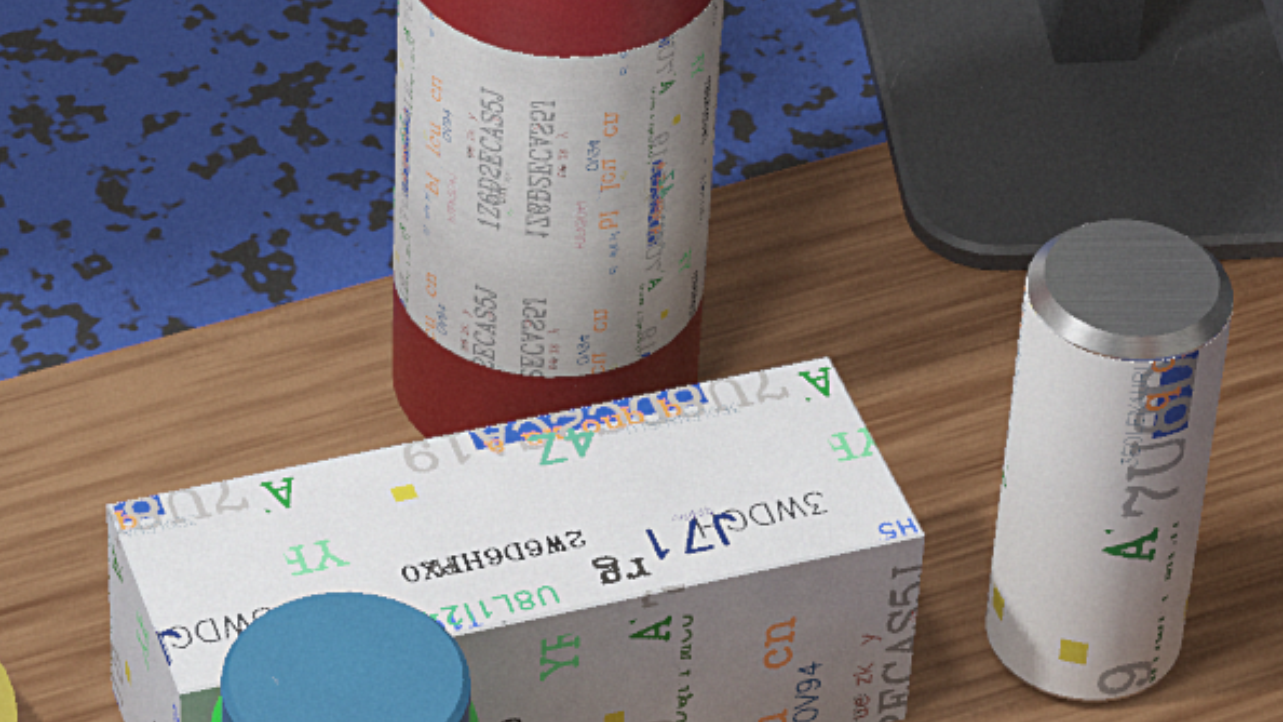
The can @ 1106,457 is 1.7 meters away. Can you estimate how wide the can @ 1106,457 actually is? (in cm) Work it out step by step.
Depth ≈ 170.0 cm (from the question)
Edge pixels: (1007, 446), (1205, 474)
Size in the image = √((1205 - 1007)² + (474 - 446)²) = 200 px
Focal length ≈ 5550 px
True size = depth × size in the image / focal length = 170.0 × 200 / 5550 = 6.1 cm
